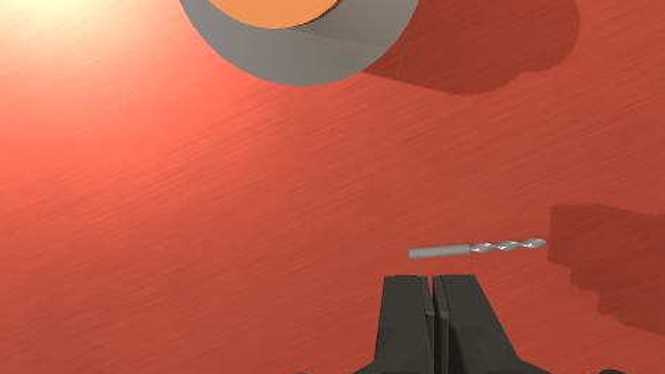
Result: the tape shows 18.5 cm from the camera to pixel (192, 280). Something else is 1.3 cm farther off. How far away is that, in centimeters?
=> It works out to 19.8 cm.
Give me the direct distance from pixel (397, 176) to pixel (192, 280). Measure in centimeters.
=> The 3D distance between pixel (397, 176) and pixel (192, 280) comes to 7.4 cm.
